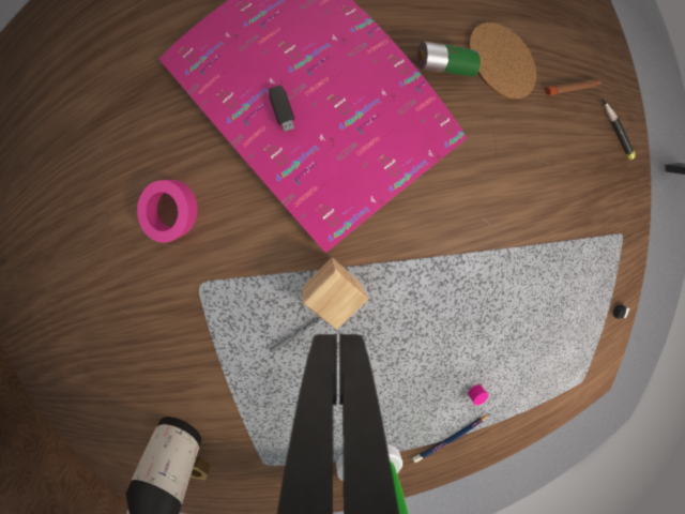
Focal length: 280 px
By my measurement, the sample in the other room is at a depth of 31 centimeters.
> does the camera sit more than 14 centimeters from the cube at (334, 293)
Yep
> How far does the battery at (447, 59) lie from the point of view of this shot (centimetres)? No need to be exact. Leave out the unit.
18
